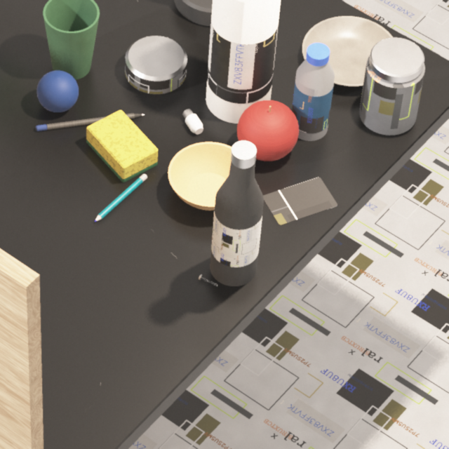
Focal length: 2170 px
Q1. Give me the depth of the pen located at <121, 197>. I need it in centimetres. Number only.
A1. 285

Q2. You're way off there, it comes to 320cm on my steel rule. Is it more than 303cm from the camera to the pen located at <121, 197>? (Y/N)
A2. Y

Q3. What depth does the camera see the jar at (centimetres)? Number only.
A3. 320

